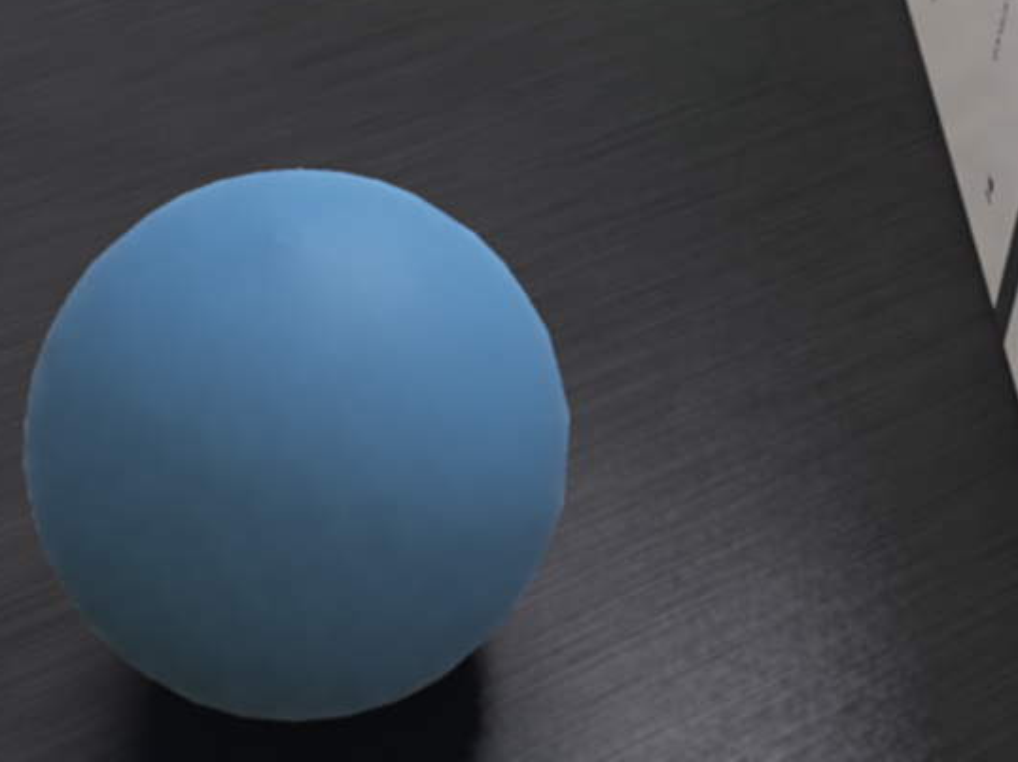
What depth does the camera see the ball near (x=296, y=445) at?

214 mm.

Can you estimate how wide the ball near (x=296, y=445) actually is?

63 mm.

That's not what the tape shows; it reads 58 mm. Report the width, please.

58 mm.

